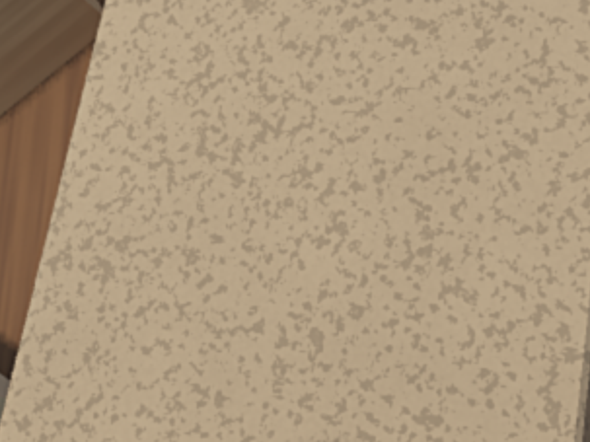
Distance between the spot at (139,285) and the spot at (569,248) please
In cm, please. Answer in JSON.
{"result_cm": 5.8}
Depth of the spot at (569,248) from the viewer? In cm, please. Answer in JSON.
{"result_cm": 14.3}
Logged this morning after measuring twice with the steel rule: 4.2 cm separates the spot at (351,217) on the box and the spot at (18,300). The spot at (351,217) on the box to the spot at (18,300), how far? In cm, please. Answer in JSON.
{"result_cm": 4.2}
